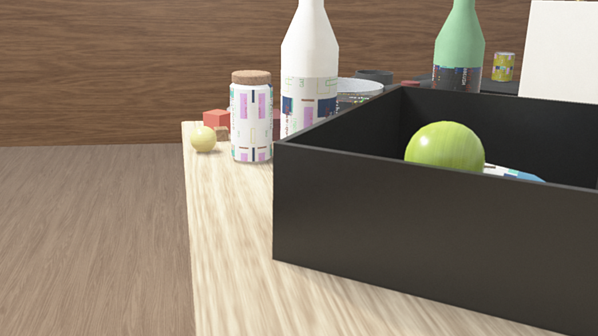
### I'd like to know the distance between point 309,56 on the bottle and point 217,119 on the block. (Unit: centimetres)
34.2 centimetres.

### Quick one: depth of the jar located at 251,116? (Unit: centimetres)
80.6 centimetres.

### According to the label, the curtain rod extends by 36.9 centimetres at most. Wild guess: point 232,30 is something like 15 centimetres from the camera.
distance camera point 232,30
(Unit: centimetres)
358.6 centimetres.

